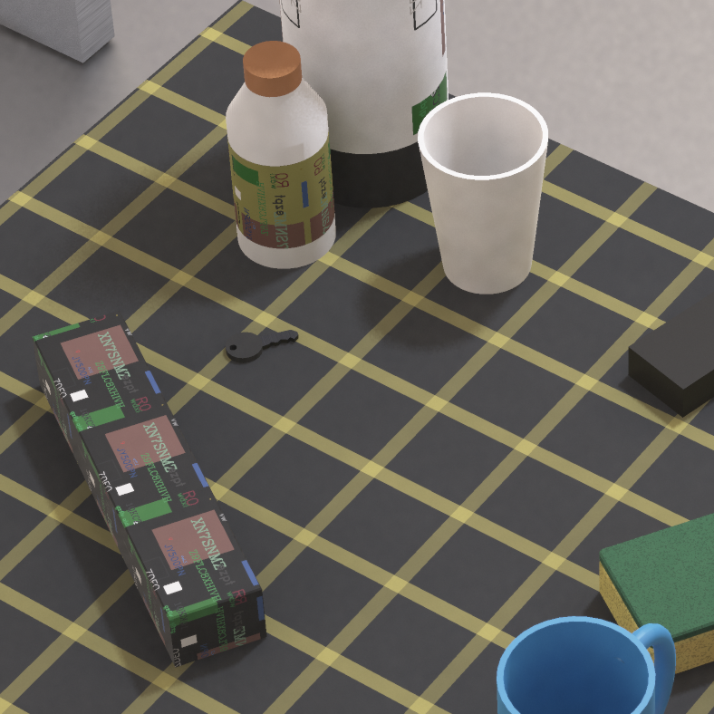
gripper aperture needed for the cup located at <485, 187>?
~0.06 m
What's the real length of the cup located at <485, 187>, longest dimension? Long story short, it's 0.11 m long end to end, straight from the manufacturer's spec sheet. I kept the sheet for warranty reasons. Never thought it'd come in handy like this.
0.11 m
